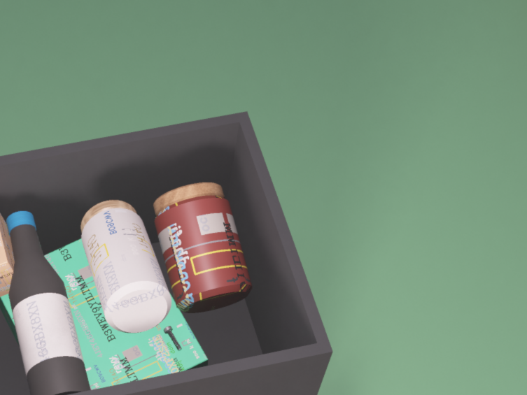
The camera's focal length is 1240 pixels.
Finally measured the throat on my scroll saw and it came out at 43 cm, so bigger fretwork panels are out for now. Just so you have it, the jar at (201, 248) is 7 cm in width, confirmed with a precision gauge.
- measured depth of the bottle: 109 cm
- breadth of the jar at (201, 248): 7 cm
